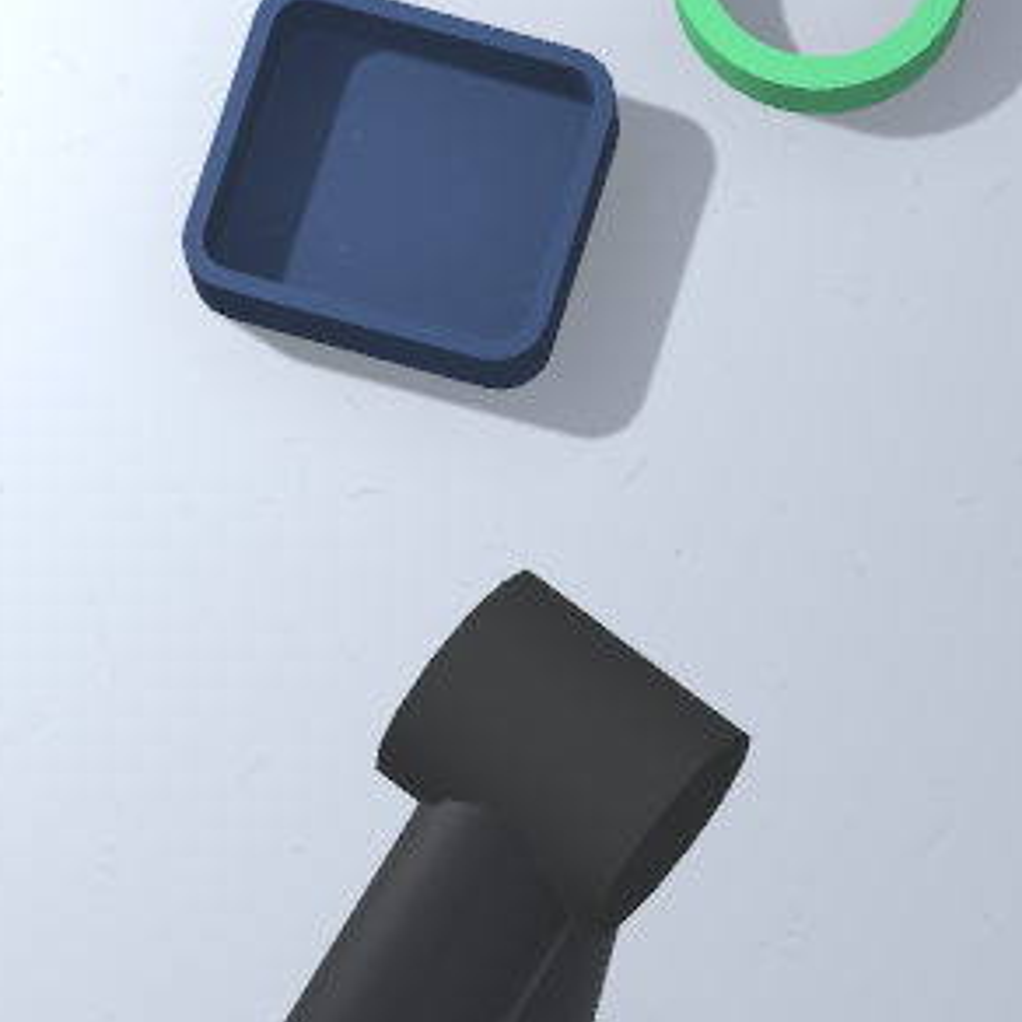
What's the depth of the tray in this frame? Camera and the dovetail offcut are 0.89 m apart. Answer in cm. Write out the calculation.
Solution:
Actual size ~ 12.4 cm
Opposite edges: (217, 132), (585, 233)
Size in the image = sqrt((585 - 217)**2 + (233 - 132)**2) = 382 px
Focal length ~ 6180 px
Distance from the camera = focal length * actual size / size in the image = 6180 * 12.4 / 382 = 200.6 cm
